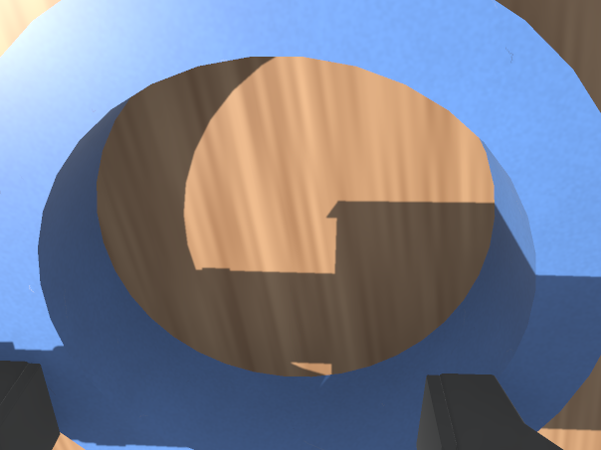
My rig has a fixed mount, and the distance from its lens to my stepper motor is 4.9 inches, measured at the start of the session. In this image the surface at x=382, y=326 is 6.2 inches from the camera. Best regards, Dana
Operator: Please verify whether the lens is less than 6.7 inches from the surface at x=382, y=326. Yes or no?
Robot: yes
